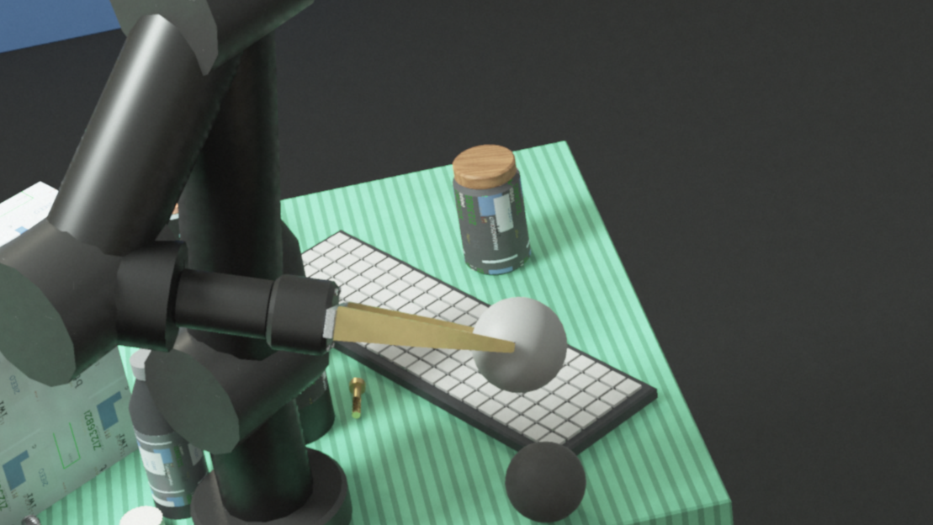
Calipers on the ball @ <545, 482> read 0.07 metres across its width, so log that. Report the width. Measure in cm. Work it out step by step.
True size = 7.0 cm (given)
So the width is 7.0 cm.
